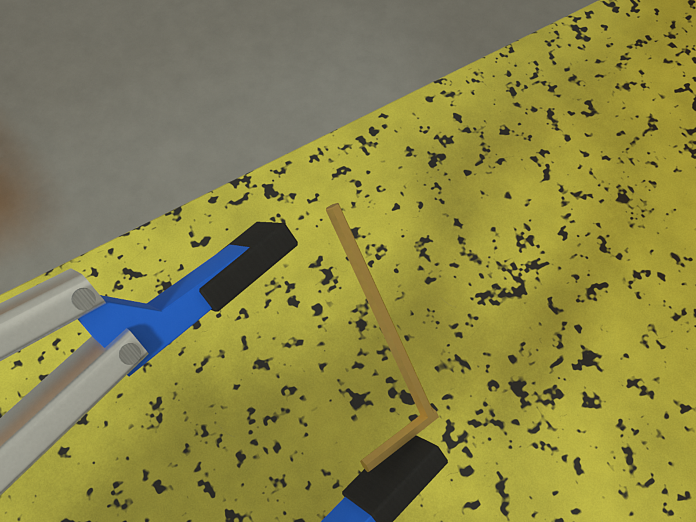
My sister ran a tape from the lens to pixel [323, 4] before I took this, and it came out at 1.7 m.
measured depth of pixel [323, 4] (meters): 1.7
